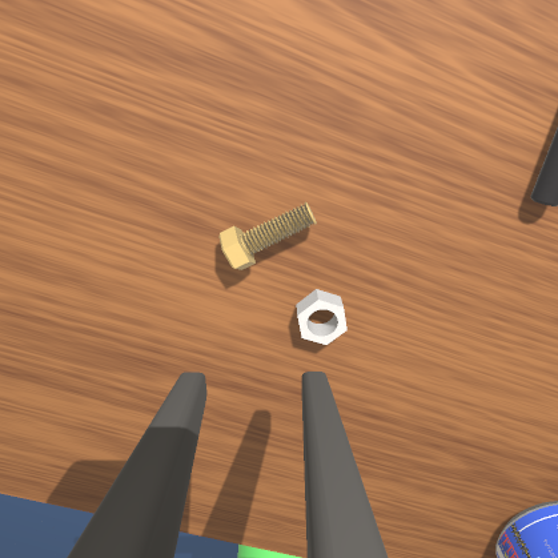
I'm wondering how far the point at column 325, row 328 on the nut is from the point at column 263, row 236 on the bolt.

~4.3 cm

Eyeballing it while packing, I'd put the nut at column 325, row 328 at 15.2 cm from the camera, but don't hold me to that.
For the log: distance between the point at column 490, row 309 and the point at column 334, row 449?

~10.1 cm

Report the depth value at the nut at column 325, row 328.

~16 cm

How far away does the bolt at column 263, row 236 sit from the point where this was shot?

~14 cm

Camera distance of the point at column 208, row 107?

~13.2 cm

